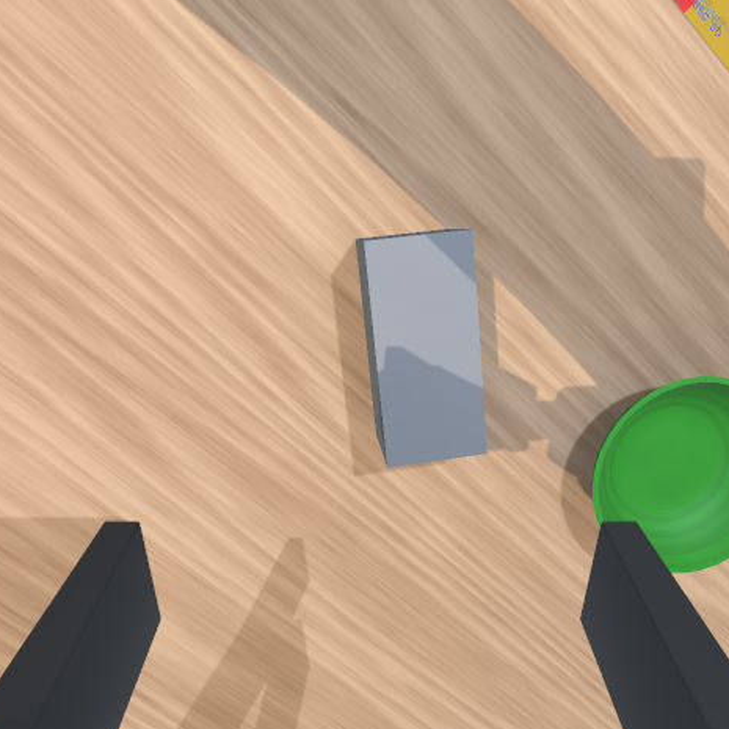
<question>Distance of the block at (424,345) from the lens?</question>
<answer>Somewhere near 23.8 centimeters.</answer>
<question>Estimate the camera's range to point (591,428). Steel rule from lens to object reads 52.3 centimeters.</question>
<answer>52.3 centimeters from the camera.</answer>
